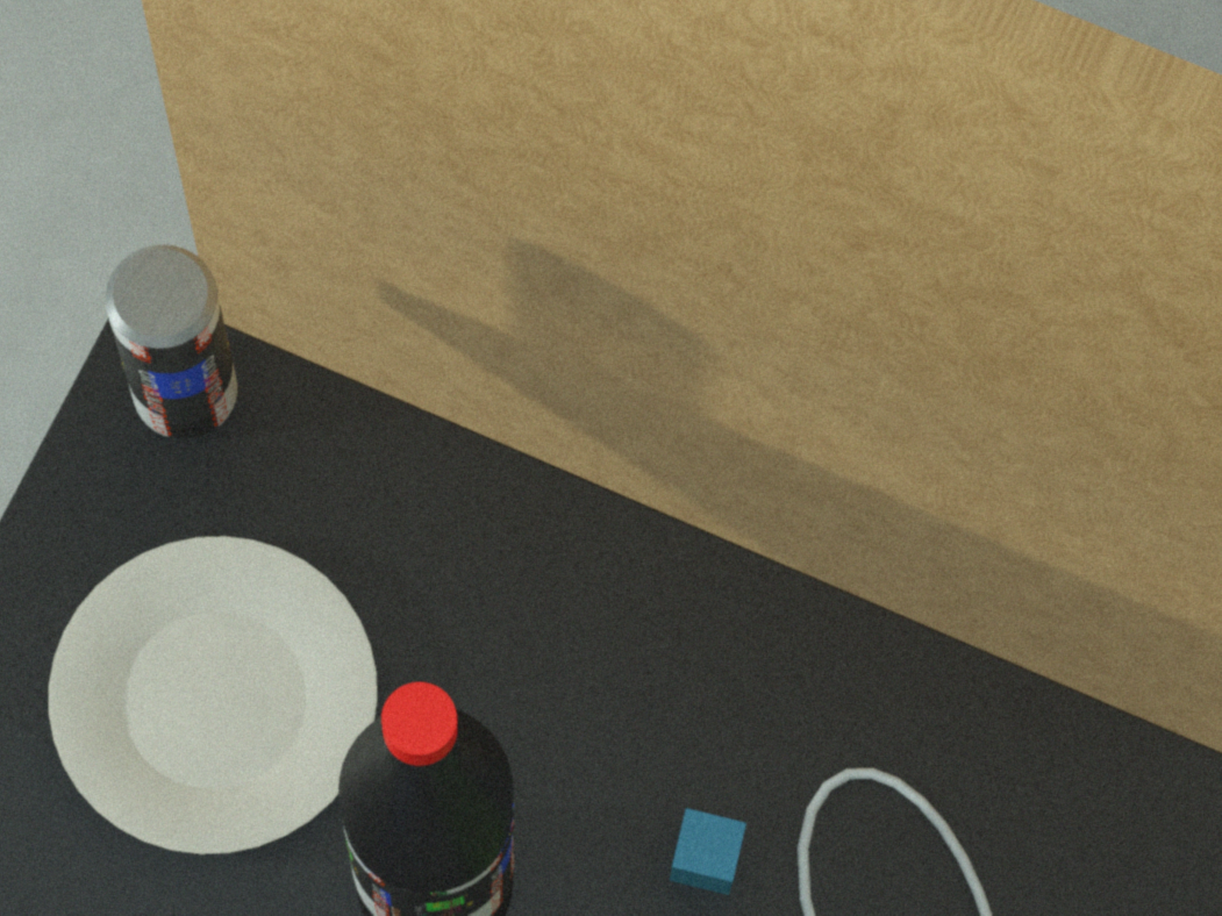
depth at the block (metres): 1.61
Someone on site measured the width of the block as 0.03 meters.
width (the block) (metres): 0.03
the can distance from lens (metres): 1.66
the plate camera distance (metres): 1.74
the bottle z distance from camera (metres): 1.48
